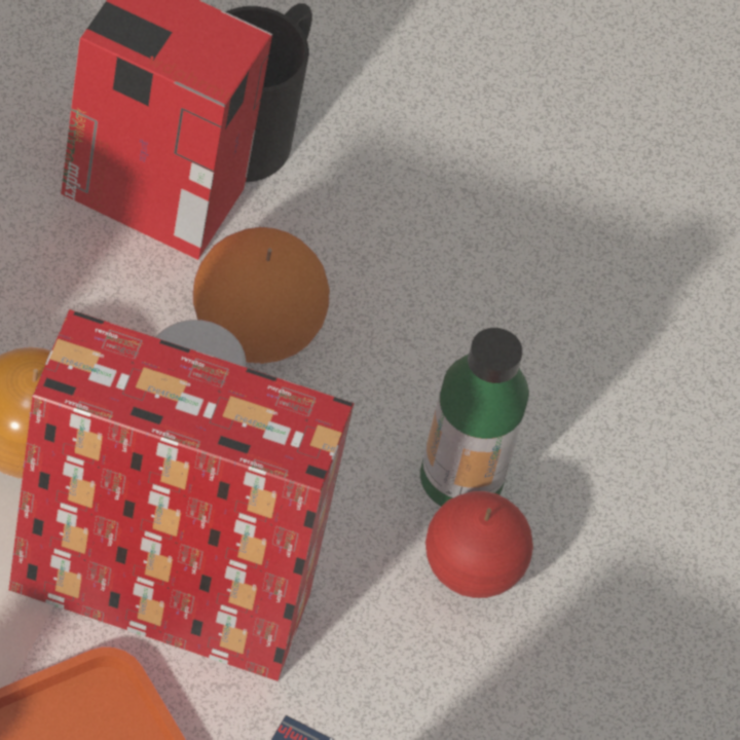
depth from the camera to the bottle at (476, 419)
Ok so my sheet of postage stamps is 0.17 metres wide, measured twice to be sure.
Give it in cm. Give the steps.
Actual span: about 5.0 cm
Opposite edges: (436, 407), (519, 430)
Span in pixels = sqrt((519 - 436)^2 + (430 - 407)^2) = 86 px
Focal length: about 4600 px
Depth = focal length * actual span / span in pixels = 4600 * 5.0 / 86 = 267.4 cm
